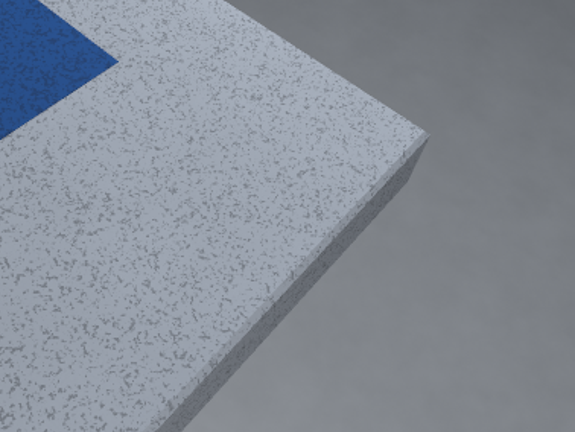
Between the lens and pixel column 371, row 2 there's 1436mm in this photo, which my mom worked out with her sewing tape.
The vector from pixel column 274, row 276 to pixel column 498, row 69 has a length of 1207mm.
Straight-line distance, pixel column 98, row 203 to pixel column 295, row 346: 806mm.
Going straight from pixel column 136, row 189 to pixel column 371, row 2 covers 1225mm.
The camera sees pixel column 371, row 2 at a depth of 1436mm.
